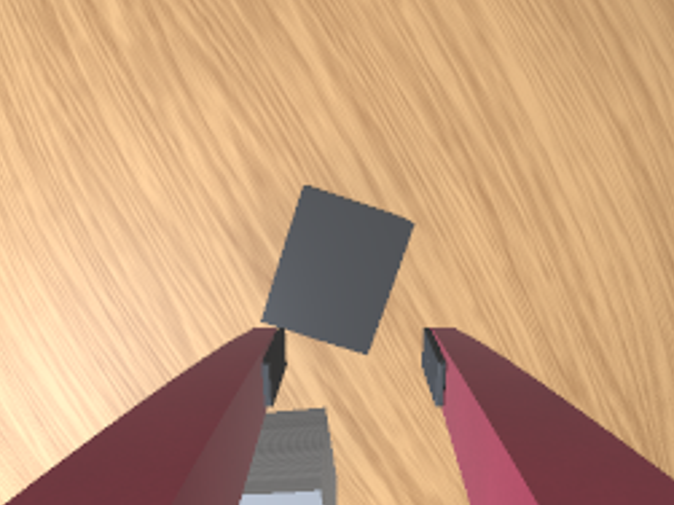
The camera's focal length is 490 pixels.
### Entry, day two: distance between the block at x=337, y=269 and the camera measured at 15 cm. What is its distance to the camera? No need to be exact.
It's 15 cm away.

